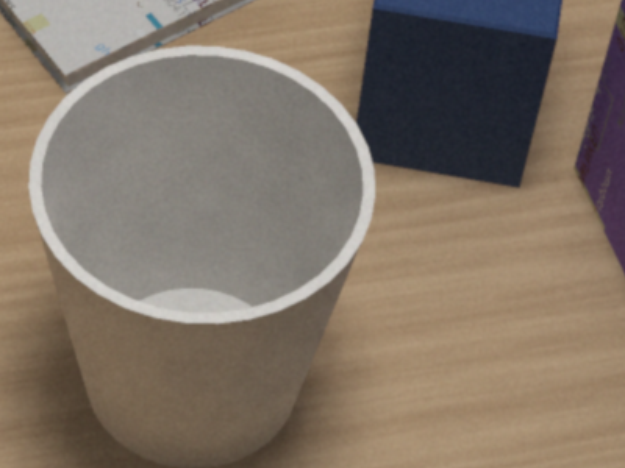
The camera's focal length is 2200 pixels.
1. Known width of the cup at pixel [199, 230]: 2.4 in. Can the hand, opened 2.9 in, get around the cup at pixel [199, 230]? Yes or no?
yes
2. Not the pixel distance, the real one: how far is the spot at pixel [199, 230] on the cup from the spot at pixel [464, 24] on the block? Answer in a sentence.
It comes to 2.8 in.
